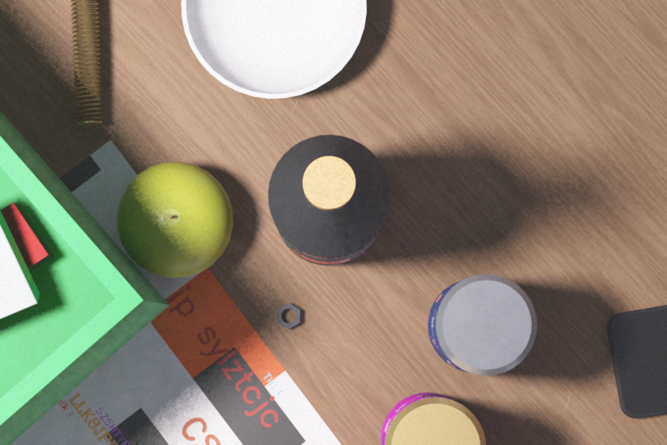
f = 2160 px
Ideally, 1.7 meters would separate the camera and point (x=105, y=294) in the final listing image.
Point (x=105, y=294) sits 1.52 meters from the camera.
